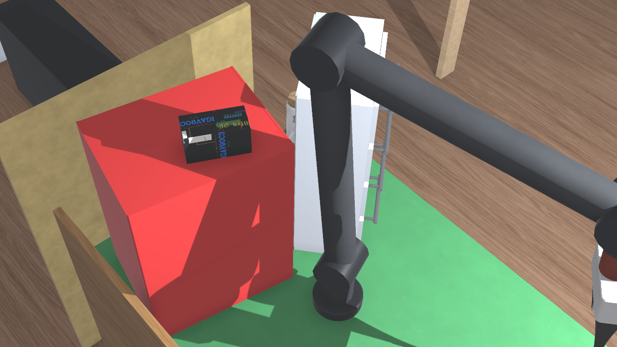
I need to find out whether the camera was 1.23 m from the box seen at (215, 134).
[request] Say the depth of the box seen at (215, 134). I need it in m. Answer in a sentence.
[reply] The box seen at (215, 134) sits about 1.42 m away.
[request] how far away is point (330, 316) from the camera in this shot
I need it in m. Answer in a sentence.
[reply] I'd estimate 1.77 m.
